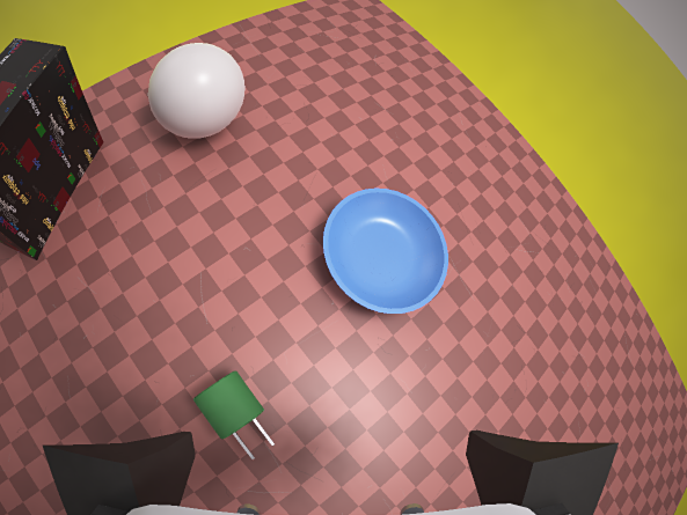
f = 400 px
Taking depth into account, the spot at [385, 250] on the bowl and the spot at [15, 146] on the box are 22.2 cm apart.
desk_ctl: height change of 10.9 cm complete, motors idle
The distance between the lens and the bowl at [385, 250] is 25 cm.
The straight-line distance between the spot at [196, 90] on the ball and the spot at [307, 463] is 21.8 cm.
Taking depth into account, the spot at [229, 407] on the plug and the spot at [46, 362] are 11.6 cm apart.
